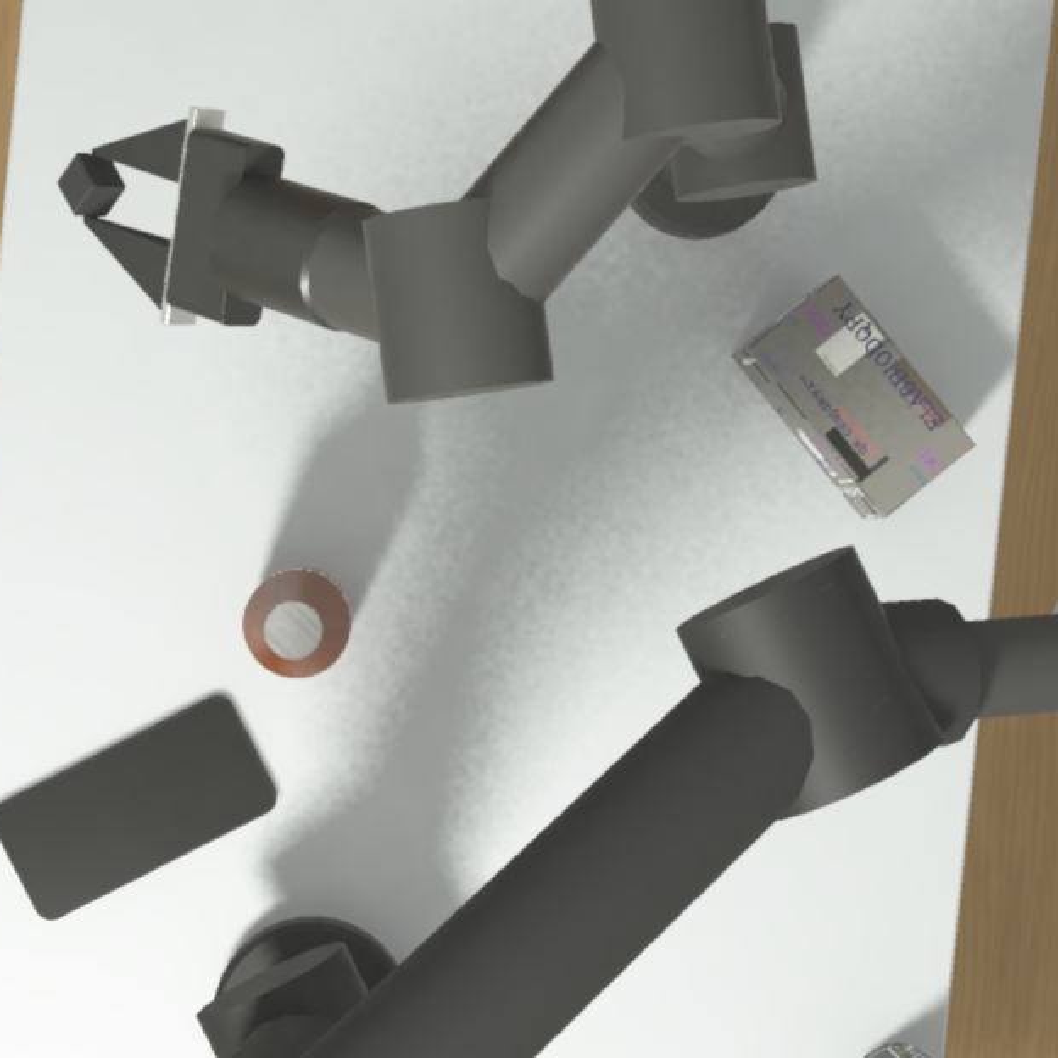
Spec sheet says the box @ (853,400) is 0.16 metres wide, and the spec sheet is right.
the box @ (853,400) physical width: 0.16 metres.
